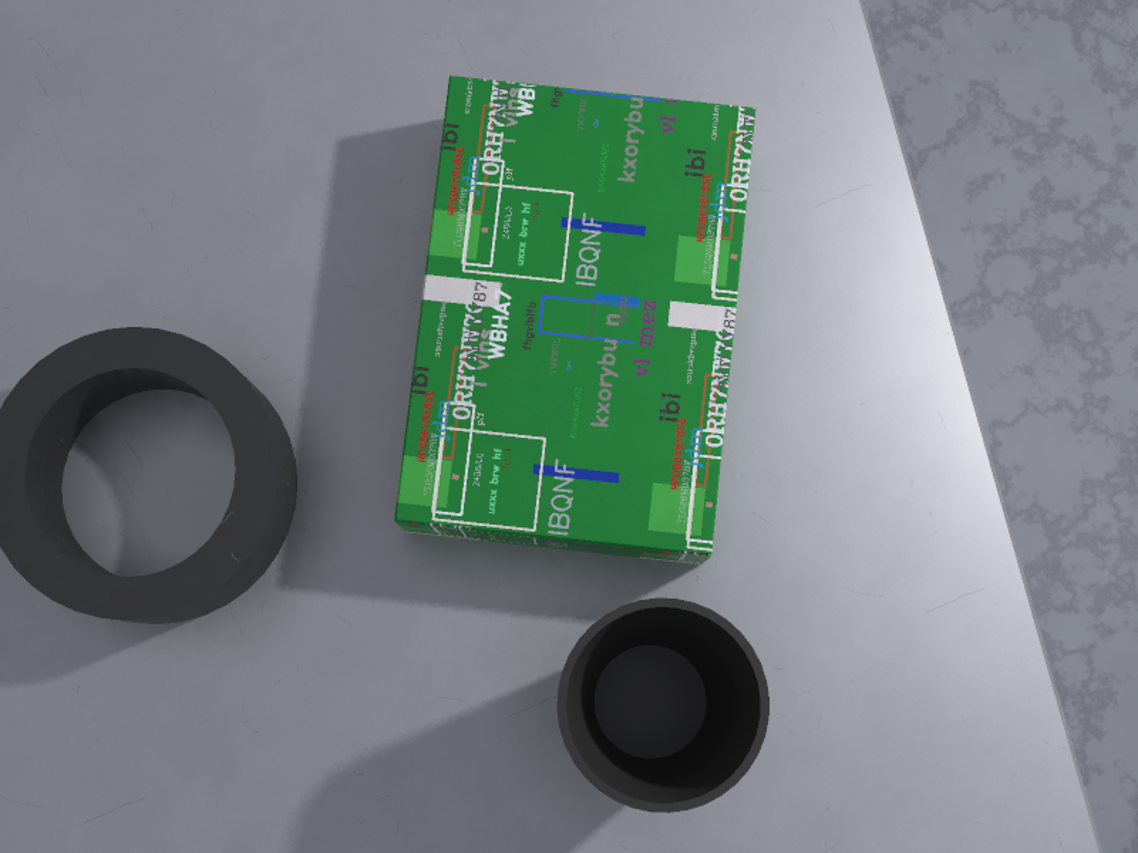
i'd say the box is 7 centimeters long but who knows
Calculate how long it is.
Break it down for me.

Distance ≈ 67.1 cm
Opposite edges: (551, 547), (600, 92)
Size in pixels = √((600 - 551)² + (547 - 92)²) = 458 px
Focal length ≈ 1820 px
Real size = distance · size in pixels / focal length = 67.1 · 458 / 1820 = 16.9 cm
